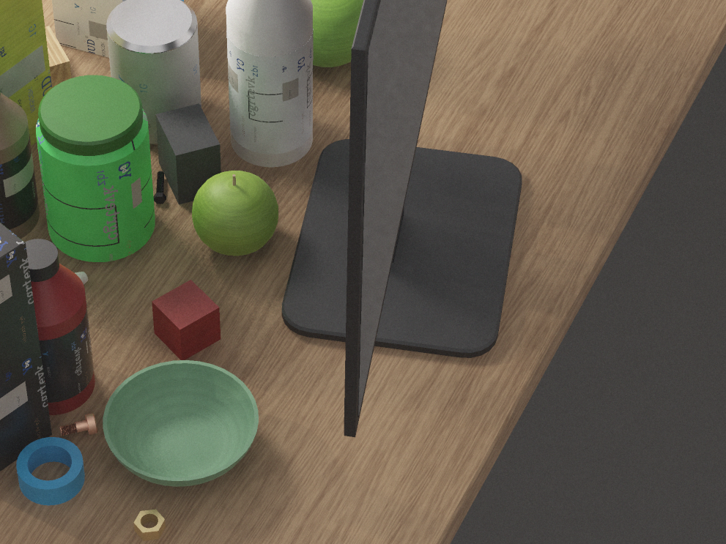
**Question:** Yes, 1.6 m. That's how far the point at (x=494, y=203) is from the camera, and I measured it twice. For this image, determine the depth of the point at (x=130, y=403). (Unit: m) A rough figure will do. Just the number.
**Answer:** 1.5

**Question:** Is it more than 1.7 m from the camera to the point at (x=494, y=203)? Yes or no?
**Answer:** no

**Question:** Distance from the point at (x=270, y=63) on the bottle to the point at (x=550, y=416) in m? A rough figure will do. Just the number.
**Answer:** 1.1

